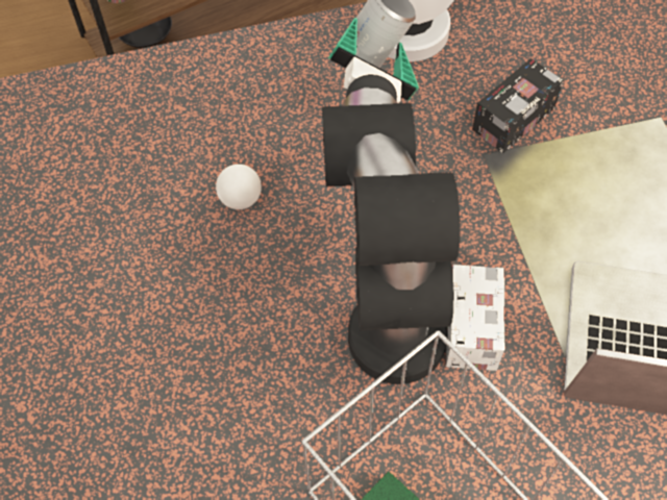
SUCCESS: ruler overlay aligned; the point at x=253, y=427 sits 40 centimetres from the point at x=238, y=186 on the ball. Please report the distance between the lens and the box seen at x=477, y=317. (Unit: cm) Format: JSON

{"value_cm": 138.6}

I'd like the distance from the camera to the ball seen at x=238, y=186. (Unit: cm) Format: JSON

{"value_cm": 152.4}

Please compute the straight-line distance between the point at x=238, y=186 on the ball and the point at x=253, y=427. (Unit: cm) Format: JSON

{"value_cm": 40}

